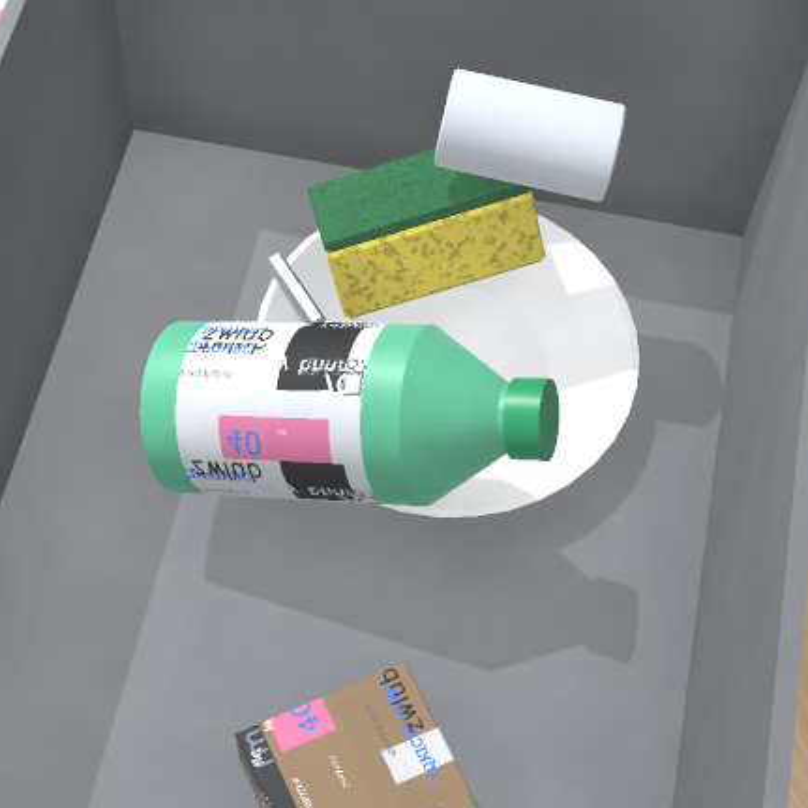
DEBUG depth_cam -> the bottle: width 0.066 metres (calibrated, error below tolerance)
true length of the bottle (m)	0.156
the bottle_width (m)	0.066
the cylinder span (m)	0.067
